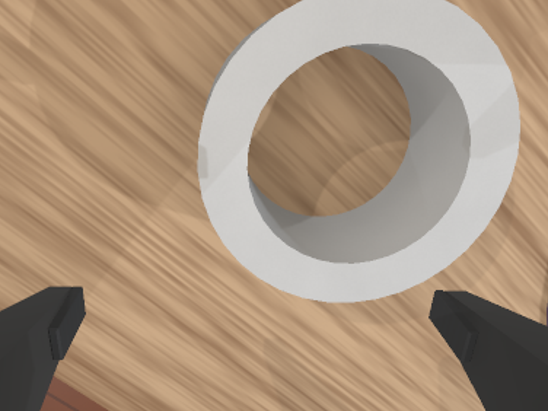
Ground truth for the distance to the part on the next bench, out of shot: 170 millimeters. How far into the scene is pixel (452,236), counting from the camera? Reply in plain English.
Pixel (452,236) has a depth from the camera of 163 millimeters.
